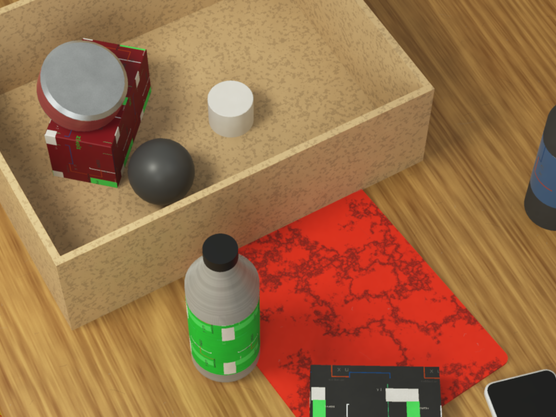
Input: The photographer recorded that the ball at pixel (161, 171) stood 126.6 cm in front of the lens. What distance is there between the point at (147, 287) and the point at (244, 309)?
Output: Roughly 16.5 cm
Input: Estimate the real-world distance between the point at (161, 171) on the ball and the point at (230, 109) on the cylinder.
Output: Roughly 11 cm
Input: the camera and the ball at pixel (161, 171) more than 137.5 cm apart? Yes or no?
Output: No
